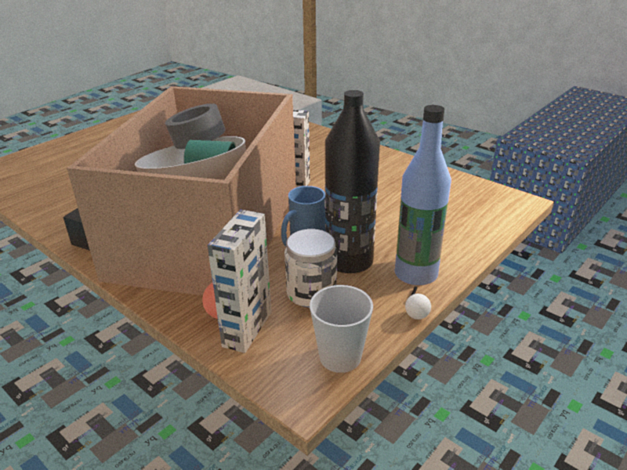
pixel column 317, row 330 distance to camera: 767 millimetres
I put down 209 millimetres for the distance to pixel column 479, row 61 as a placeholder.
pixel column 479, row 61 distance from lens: 3345 millimetres
